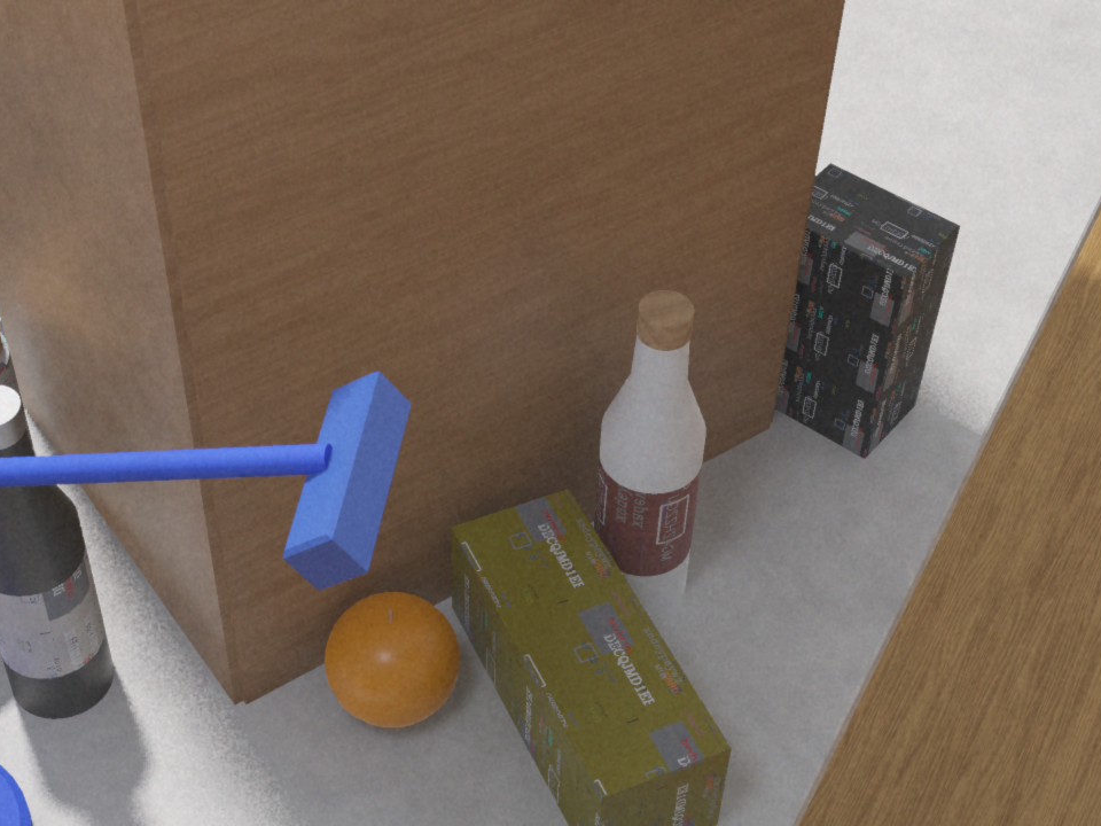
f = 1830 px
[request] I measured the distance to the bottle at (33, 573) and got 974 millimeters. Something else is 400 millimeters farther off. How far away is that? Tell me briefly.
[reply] Going by the figure you gave, it's 1374 millimeters.
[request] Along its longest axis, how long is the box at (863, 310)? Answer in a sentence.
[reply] The longest visible dimension of the box at (863, 310) is 175 millimeters.
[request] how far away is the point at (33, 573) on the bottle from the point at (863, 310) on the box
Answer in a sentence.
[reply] Measured in 3D, the distance from the point at (863, 310) on the box to the point at (33, 573) on the bottle is 525 millimeters.
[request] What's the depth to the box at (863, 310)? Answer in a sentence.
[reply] The camera is separated from the box at (863, 310) by 1148 millimeters.
